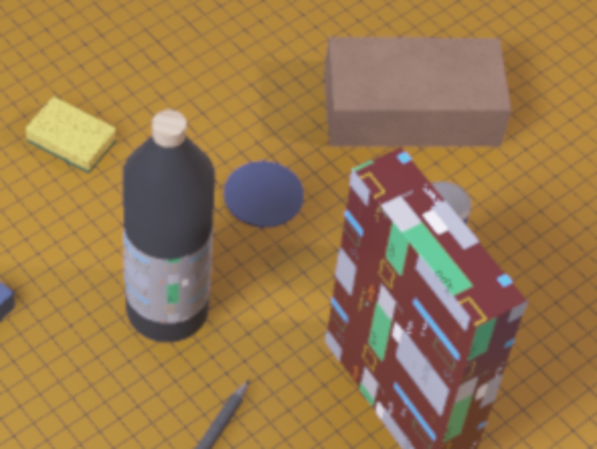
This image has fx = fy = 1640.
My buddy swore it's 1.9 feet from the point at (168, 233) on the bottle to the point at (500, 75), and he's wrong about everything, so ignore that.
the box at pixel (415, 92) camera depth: 6 feet
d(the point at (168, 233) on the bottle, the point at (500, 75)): 1.6 feet
